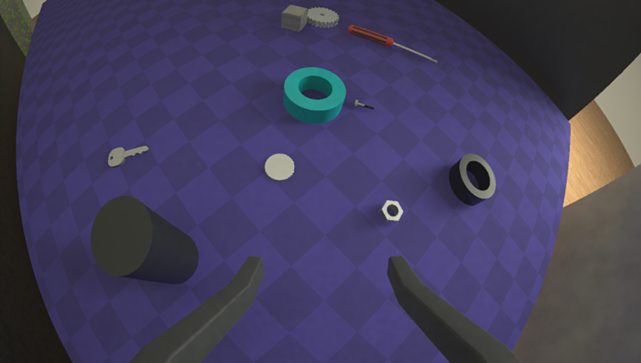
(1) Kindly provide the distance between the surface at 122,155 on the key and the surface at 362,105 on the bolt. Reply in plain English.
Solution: Just about 23.5 centimeters.
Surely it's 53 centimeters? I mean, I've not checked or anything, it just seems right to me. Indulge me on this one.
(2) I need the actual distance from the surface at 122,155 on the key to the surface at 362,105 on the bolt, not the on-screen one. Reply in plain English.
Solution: Estimated: 23.5 centimeters.
